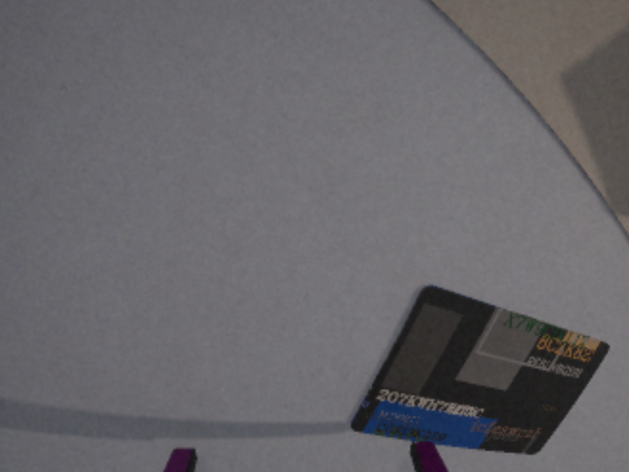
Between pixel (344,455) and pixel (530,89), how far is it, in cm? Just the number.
12.5

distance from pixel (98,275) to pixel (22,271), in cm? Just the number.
2.4

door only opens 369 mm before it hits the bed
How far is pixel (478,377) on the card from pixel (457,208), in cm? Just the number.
5.7

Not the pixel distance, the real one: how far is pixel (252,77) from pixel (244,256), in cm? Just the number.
4.3

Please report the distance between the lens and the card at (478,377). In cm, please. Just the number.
12.9

